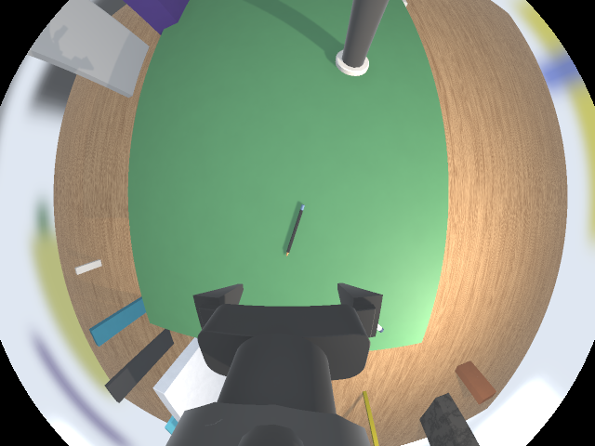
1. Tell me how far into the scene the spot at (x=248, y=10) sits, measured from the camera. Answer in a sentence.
Along the camera's viewing axis, the spot at (x=248, y=10) is 0.388 m out.
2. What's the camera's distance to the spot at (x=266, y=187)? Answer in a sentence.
Along the camera's viewing axis, the spot at (x=266, y=187) is 0.457 m out.
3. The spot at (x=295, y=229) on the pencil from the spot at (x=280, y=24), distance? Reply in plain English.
Straight-line distance, the spot at (x=295, y=229) on the pencil to the spot at (x=280, y=24): 0.633 m.
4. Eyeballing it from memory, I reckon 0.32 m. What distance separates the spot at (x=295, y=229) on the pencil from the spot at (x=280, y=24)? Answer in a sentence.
The Euclidean distance from the spot at (x=295, y=229) on the pencil to the spot at (x=280, y=24) measures 0.633 m.
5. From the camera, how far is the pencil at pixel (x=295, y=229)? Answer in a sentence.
The camera sees the pencil at pixel (x=295, y=229) at a depth of 0.457 m.
